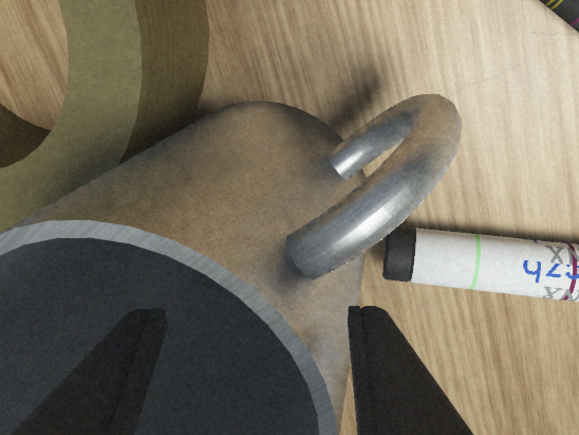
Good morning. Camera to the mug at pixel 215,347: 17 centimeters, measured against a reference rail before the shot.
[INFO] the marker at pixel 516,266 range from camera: 16 centimeters
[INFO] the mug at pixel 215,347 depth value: 17 centimeters
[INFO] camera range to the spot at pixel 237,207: 9.5 centimeters
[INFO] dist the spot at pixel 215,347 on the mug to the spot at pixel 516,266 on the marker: 10.1 centimeters
